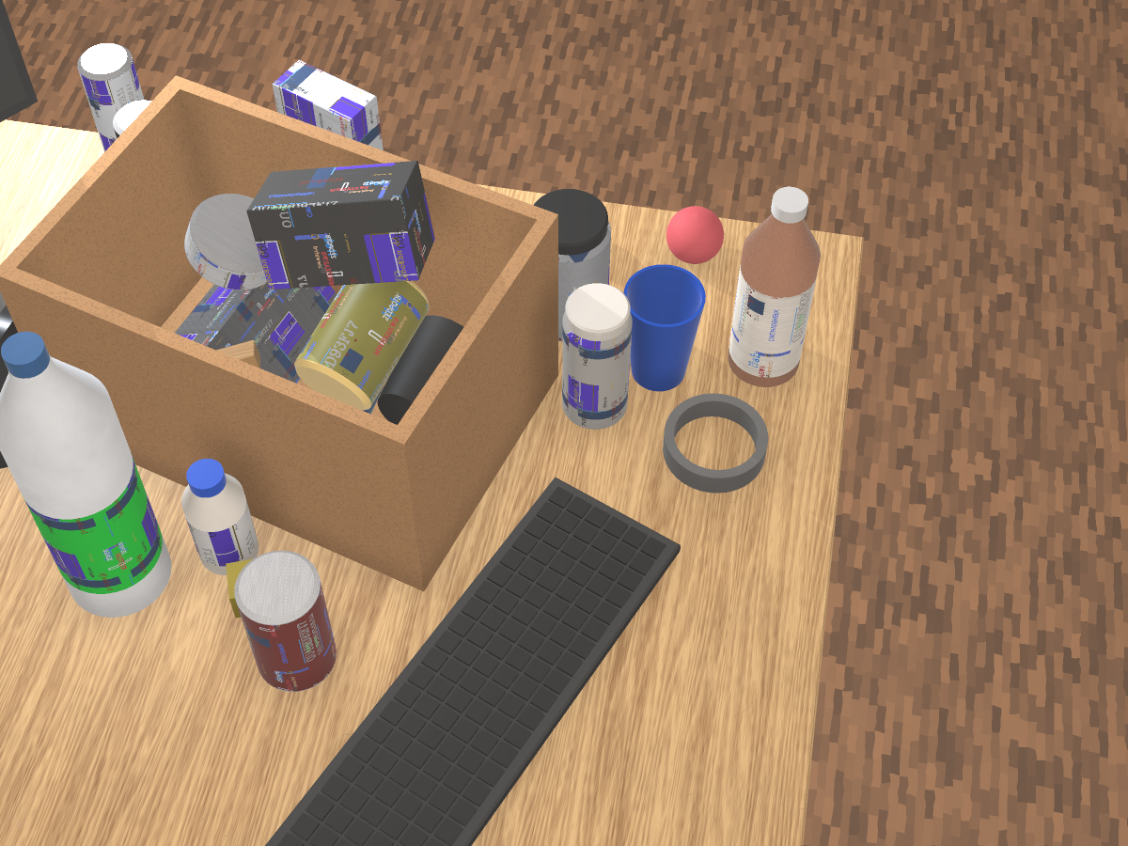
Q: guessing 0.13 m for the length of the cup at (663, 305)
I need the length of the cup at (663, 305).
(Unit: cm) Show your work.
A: Distance from the camera ≈ 146.6 cm
Edges: (662, 264), (673, 387)
Size in pixels = sqrt((673 - 662)^2 + (387 - 264)^2) = 123 px
Focal length ≈ 1600 px
Physical size = distance from the camera * size in pixels / focal length = 146.6 * 123 / 1600 = 11.3 cm
